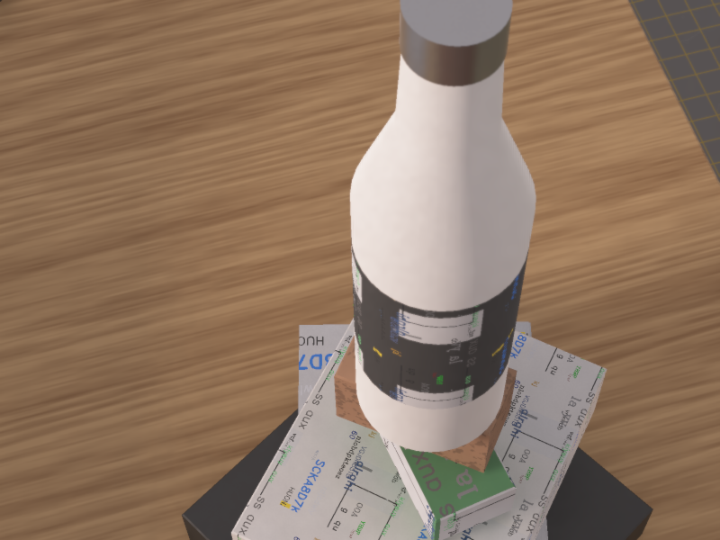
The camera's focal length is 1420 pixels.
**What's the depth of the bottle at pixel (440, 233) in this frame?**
~433 mm

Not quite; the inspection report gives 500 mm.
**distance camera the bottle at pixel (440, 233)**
500 mm

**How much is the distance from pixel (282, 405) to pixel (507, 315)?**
~348 mm

